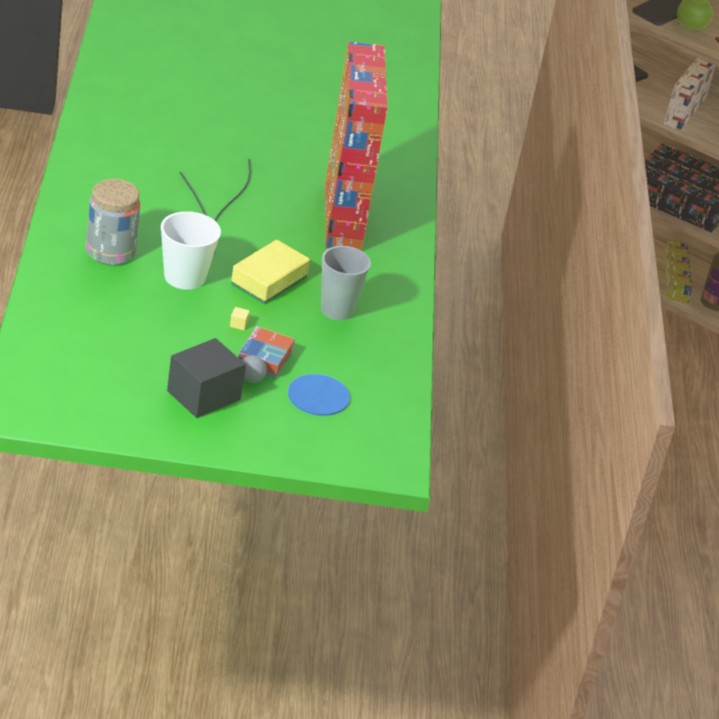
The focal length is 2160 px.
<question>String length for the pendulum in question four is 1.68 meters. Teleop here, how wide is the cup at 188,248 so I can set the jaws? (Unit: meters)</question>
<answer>0.08 meters</answer>
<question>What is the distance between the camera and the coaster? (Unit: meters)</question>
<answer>3.13 meters</answer>
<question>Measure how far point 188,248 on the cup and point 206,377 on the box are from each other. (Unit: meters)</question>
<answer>0.28 meters</answer>
